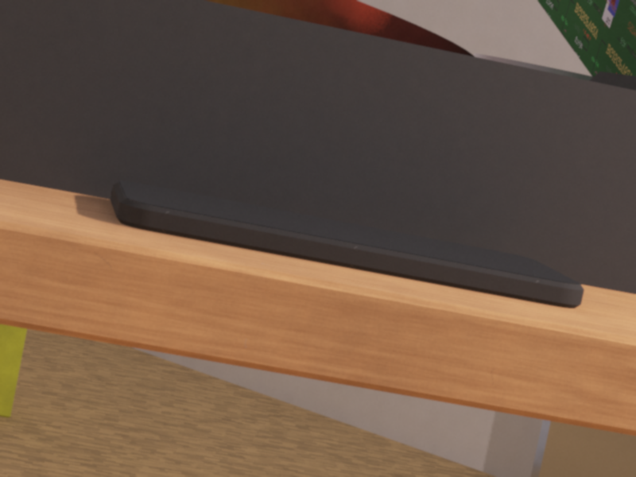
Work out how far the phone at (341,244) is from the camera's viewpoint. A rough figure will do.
~23 inches.

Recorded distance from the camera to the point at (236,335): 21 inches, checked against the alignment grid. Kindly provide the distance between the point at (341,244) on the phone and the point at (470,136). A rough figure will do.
~4 inches.

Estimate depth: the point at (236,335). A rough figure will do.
21 inches.

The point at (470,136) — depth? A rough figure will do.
~26 inches.

